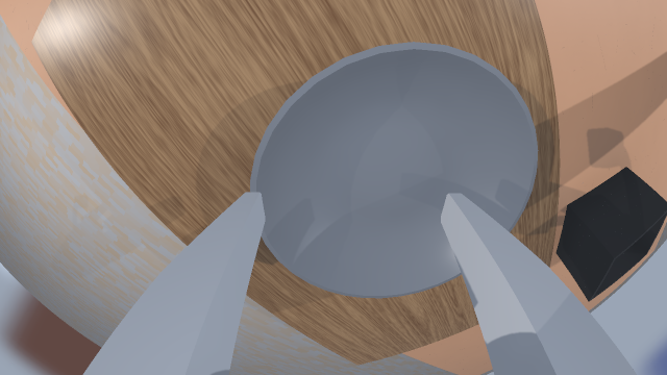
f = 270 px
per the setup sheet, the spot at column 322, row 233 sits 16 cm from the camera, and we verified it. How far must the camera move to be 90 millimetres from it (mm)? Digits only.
70
